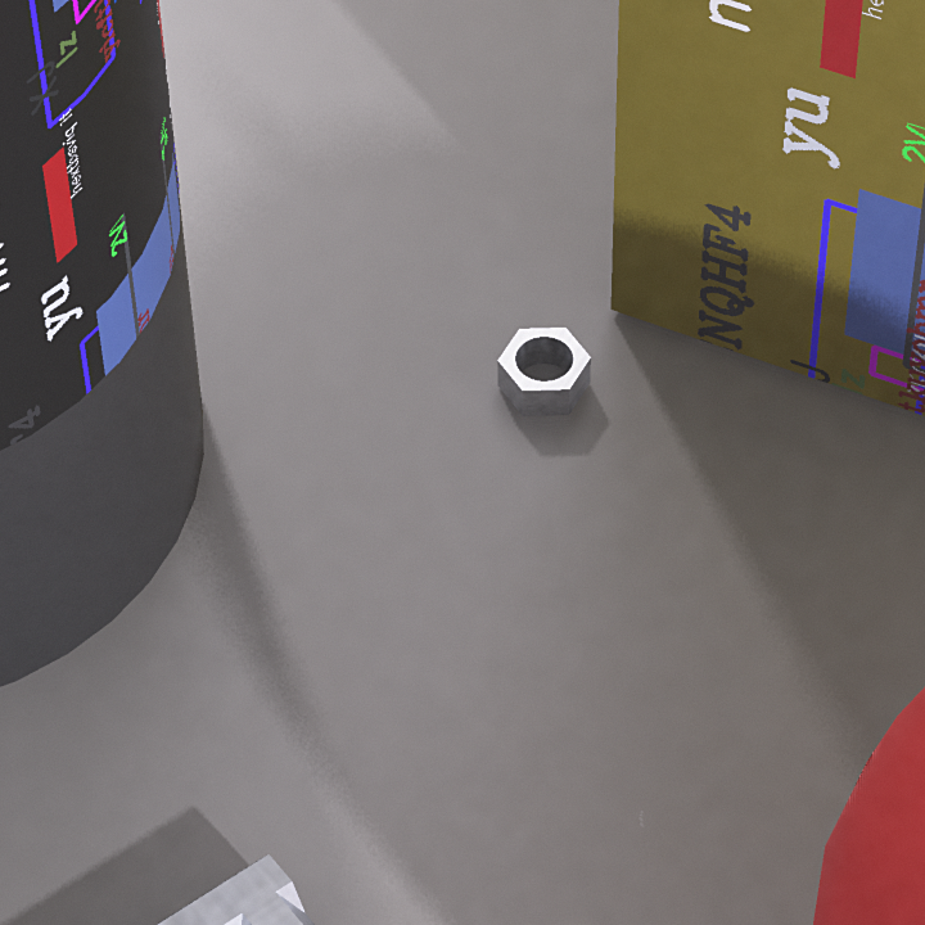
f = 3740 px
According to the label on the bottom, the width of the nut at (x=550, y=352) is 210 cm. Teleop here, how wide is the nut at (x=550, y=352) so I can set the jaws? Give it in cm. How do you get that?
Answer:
210 cm can't be right, so I'll go by the picture.
Distance ≈ 44.5 cm
Edges: (499, 371), (590, 371)
Span in pixels = 590 − 499 = 91 px
Physical span = distance × span in pixels / focal length = 44.5 × 91 / 3740 = 1.1 cm
